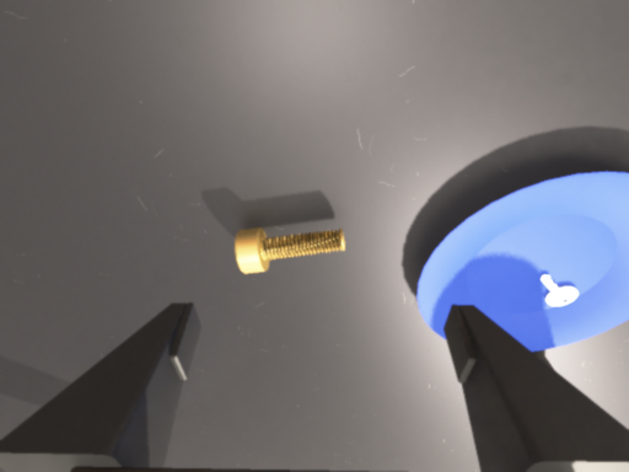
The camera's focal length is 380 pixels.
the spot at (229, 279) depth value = 30.5 centimeters
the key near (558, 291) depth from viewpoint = 29.8 centimeters
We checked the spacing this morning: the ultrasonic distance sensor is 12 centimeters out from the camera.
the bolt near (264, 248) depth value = 25.6 centimeters
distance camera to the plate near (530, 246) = 27.2 centimeters
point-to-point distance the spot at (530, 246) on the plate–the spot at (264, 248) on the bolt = 18.9 centimeters
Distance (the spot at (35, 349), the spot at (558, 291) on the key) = 47.9 centimeters
